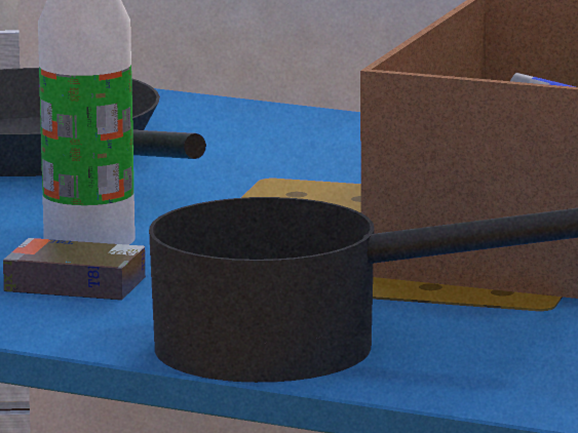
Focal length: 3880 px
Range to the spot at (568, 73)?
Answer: It's about 332 centimeters away.
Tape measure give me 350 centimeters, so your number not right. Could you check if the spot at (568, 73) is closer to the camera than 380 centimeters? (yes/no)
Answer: yes
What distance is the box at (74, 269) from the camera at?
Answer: The depth is 323 centimeters.
